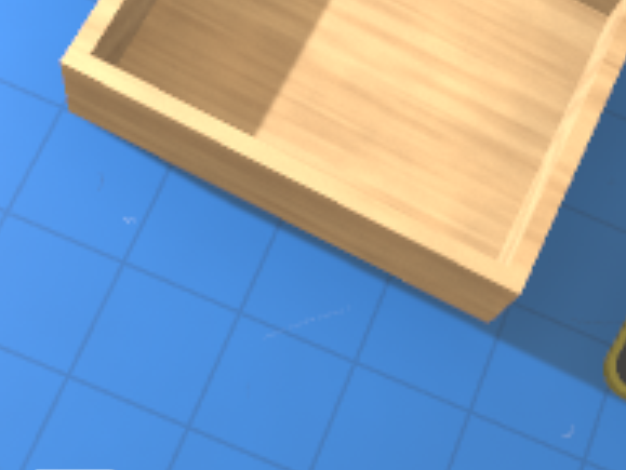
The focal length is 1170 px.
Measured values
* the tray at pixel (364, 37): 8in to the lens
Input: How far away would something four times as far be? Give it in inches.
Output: 32in
